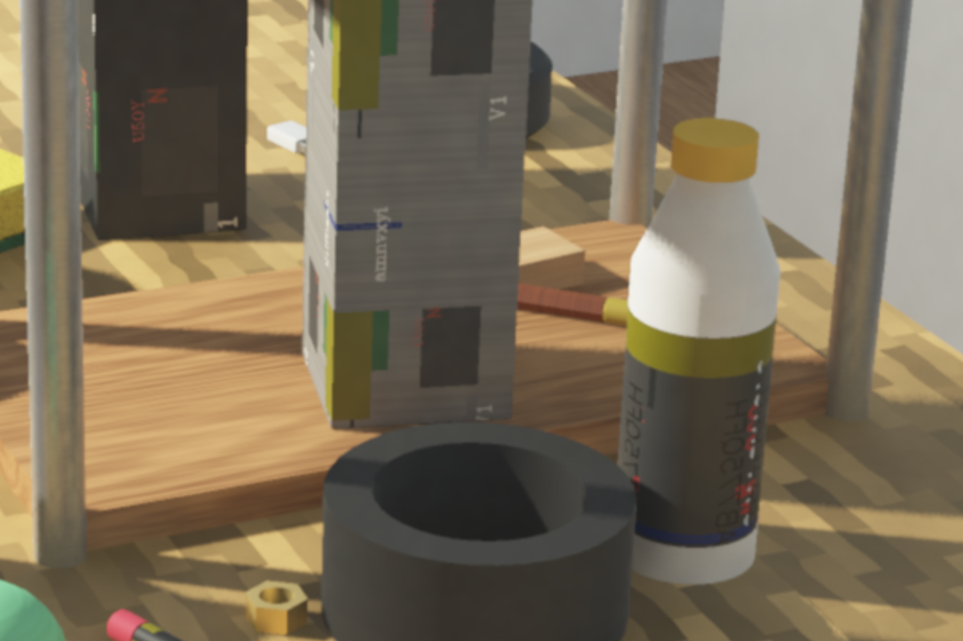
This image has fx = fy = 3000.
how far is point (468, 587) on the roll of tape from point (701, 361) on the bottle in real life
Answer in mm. 123 mm
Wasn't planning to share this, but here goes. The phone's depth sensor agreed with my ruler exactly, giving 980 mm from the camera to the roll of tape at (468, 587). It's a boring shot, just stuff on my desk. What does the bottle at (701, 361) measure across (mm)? 50 mm
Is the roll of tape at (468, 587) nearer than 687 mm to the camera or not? No
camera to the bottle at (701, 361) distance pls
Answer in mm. 1029 mm
